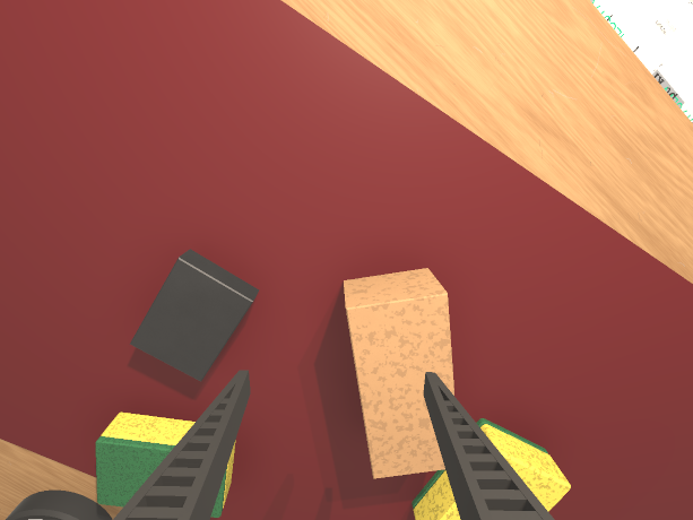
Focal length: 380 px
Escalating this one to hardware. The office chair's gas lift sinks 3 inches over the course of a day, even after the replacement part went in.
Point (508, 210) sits 10 inches from the camera.
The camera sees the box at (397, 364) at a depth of 9 inches.
